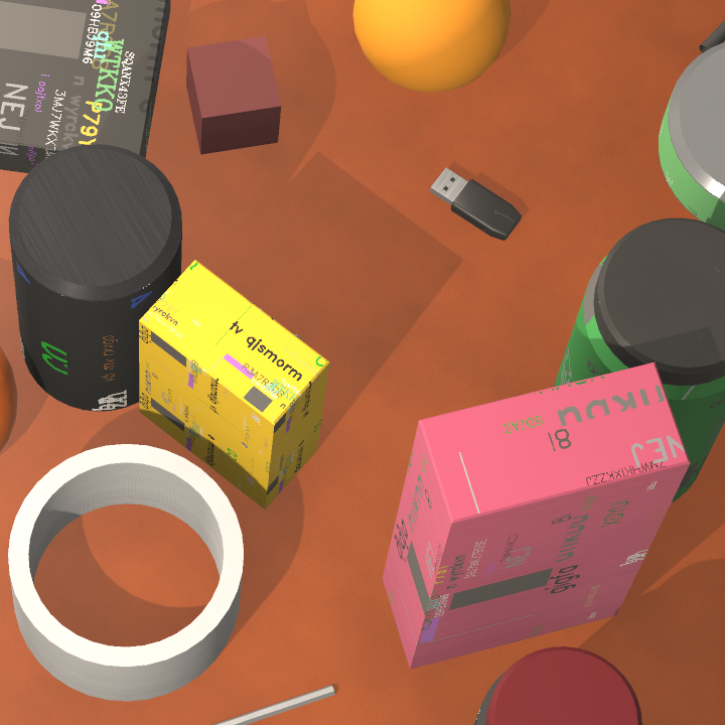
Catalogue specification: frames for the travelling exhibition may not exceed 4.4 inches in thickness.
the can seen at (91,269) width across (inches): 2.5
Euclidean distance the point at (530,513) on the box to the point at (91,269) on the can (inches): 7.8
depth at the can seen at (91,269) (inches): 43.3
